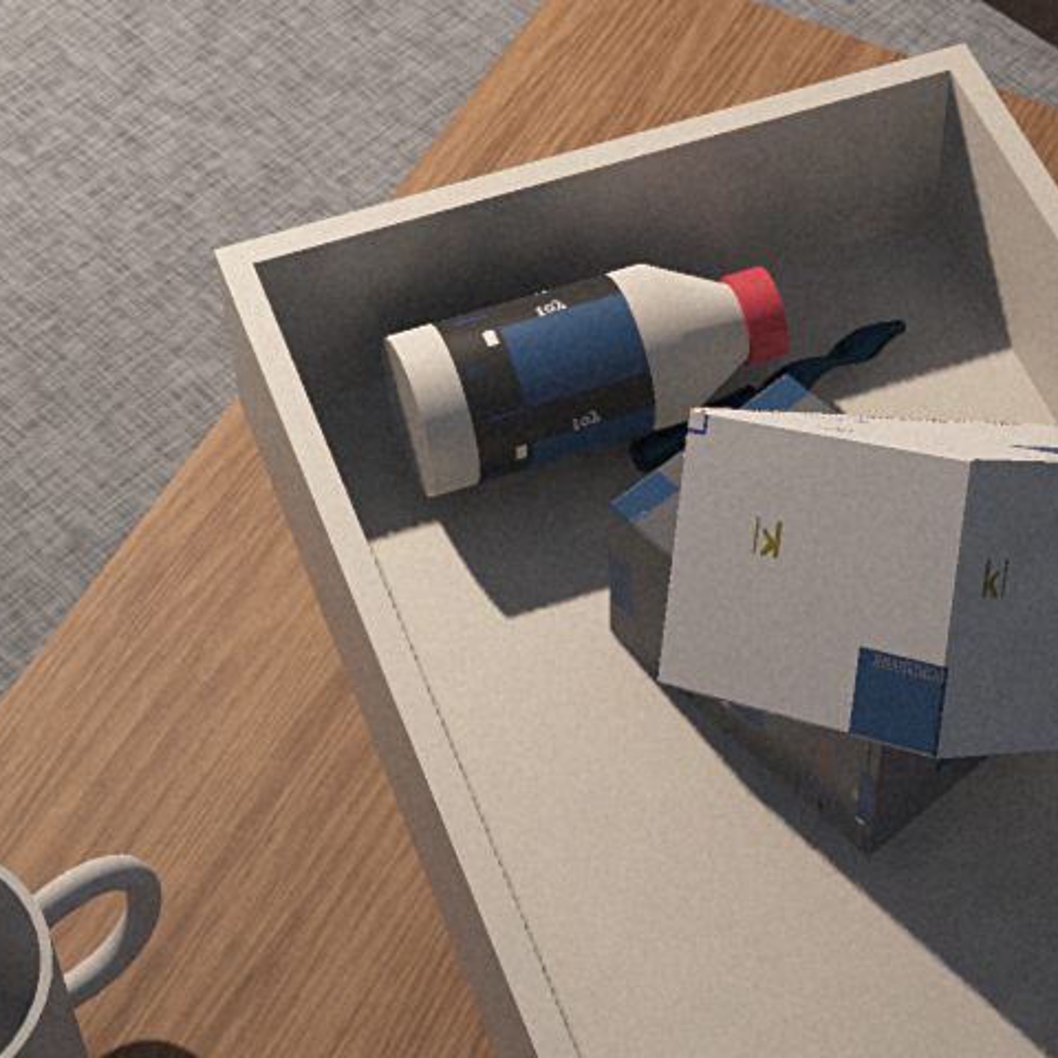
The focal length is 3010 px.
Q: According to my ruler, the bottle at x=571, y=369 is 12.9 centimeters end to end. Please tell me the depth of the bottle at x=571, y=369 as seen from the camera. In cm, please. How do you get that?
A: Physical span = 12.9 cm (your figure)
Edge pixels: (398, 420), (781, 307)
Apparent span = sqrt((781 - 398)**2 + (420 - 307)**2) = 399 px
Depth = focal length * physical span / apparent span = 3010 * 12.9 / 399 = 97.3 cm
